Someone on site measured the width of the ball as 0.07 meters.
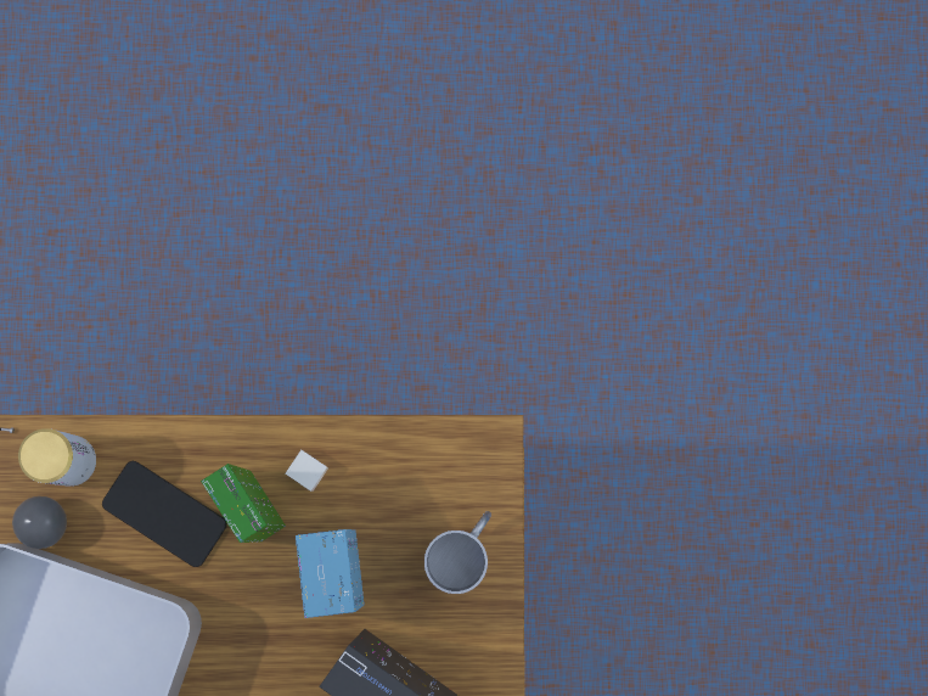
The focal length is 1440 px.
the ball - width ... 0.07 meters
